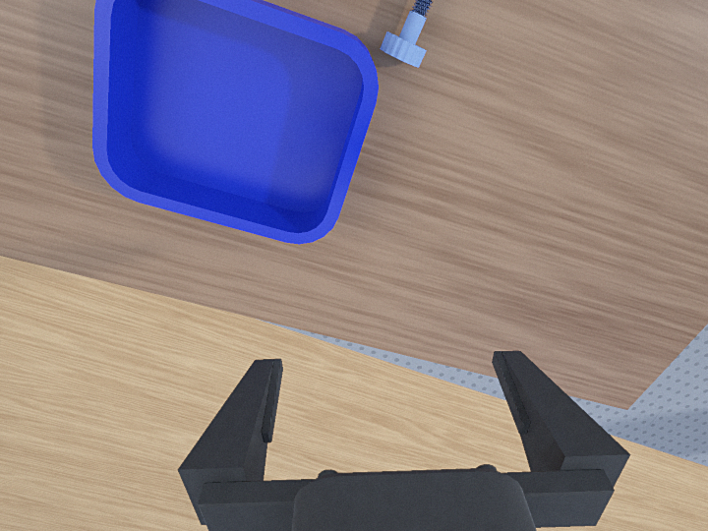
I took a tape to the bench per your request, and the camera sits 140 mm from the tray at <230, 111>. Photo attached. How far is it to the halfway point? 70 mm
